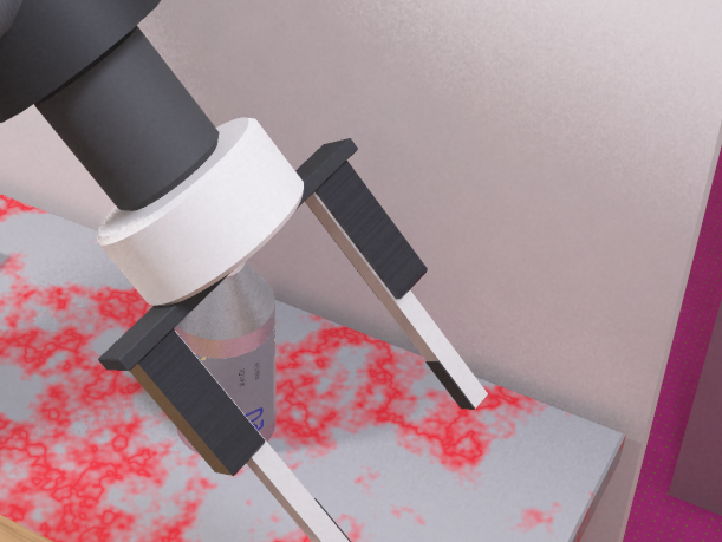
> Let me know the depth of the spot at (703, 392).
approx. 1754 mm
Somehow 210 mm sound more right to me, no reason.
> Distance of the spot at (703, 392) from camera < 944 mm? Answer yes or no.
no
